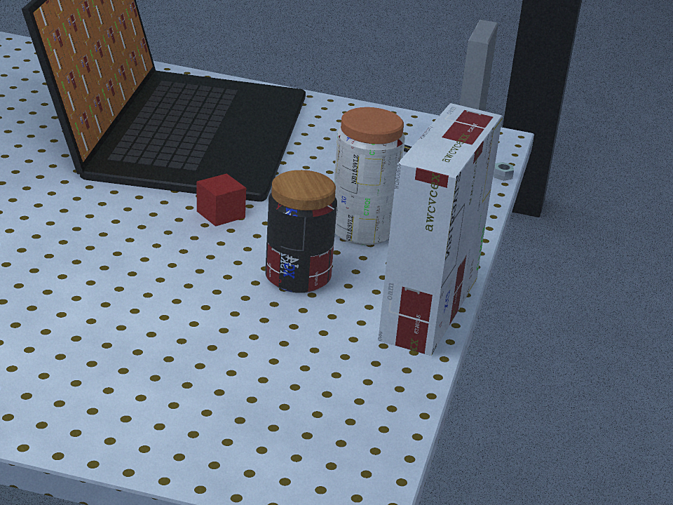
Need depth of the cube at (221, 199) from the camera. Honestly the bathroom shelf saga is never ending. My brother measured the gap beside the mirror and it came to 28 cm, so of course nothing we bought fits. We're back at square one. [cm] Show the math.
True span ≈ 5.8 cm
Edges: (196, 200), (245, 200)
Span in pixels = 245 − 196 = 49 px
Focal length ≈ 1130 px
Distance = focal length × true span ÷ span in pixels = 1130 × 5.8 ÷ 49 = 133.8 cm
